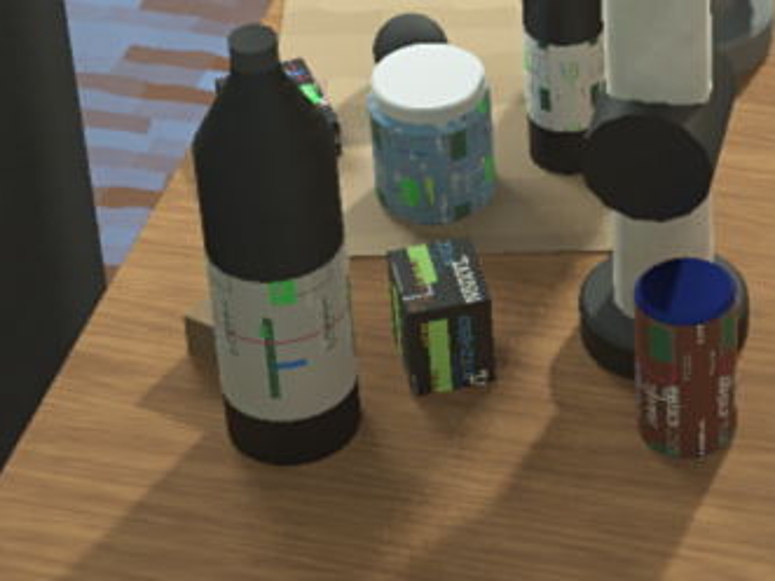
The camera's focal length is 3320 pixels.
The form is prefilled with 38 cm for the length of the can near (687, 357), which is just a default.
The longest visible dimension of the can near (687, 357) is 13 cm.
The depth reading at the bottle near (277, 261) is 205 cm.
